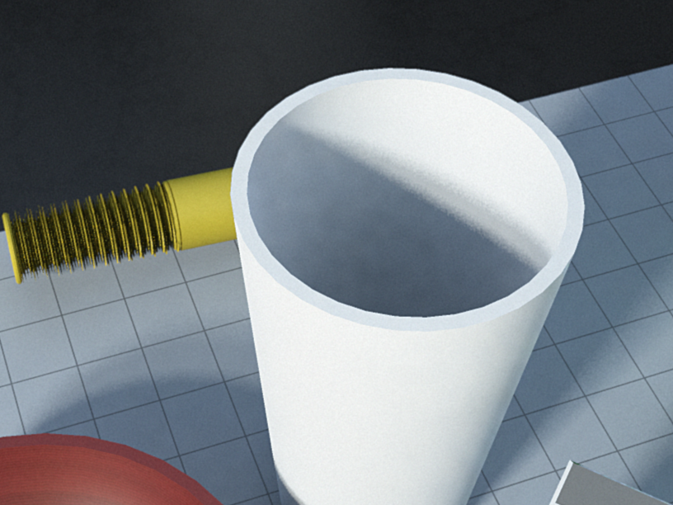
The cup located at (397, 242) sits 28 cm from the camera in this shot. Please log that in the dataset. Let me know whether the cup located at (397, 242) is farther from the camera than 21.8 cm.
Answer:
yes
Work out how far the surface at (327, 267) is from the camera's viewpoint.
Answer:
28 cm
